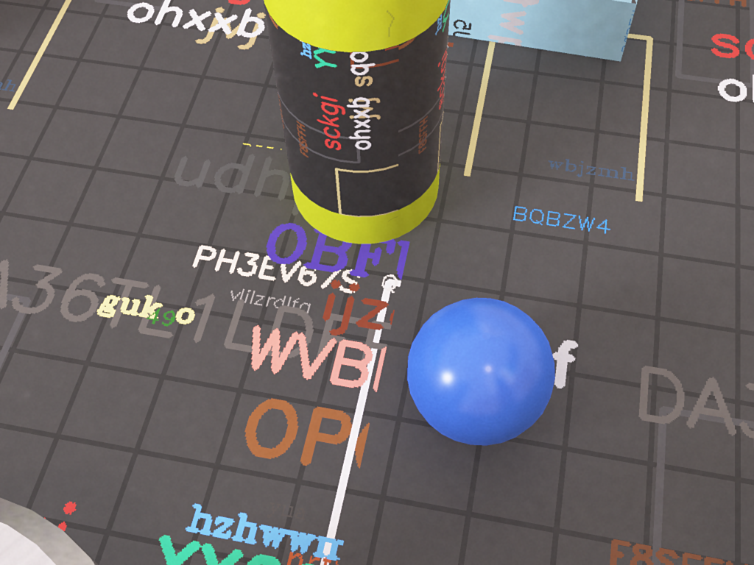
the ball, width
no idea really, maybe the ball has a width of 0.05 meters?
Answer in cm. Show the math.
Depth ~ 24.7 cm
Edge pixels: (408, 371), (554, 371)
Size in the image = 554 - 408 = 146 px
Focal length ~ 940 px
Real size = depth * size in the image / focal length = 24.7 * 146 / 940 = 3.8 cm
